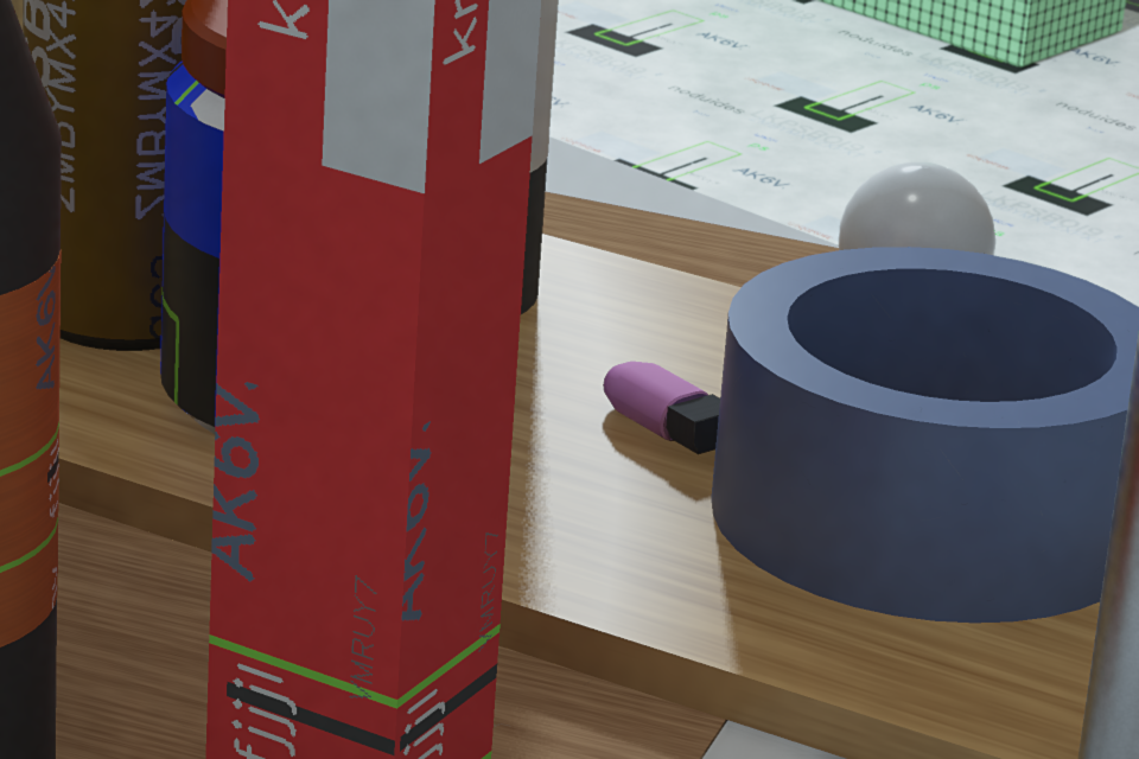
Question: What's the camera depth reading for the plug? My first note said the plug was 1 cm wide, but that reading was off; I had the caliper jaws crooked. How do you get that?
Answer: Actual size ≈ 1.5 cm
Edge pixels: (650, 430), (678, 377)
Size in pixels = √((678 − 650)² + (430 − 377)²) = 60 px
Focal length ≈ 3640 px
Distance = focal length × actual size ÷ size in pixels = 3640 × 1.5 ÷ 60 = 91.0 cm
